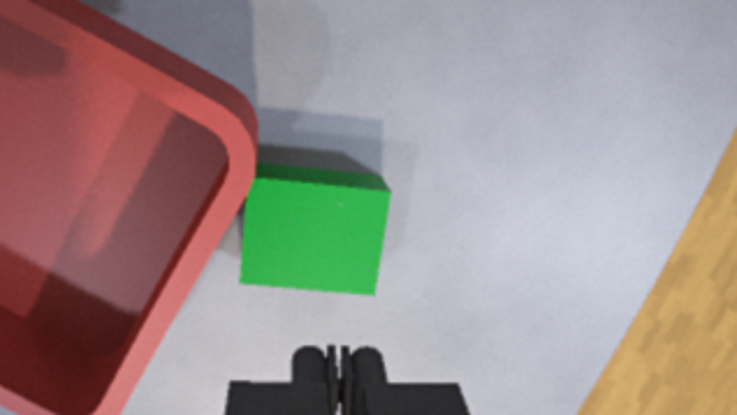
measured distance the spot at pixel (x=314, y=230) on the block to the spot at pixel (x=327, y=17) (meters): 0.078
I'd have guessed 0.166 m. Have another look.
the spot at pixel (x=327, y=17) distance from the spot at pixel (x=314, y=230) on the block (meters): 0.078
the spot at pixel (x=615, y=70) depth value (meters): 0.283
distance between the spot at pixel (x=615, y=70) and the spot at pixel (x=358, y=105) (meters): 0.105
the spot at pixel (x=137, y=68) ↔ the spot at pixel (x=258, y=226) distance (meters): 0.075
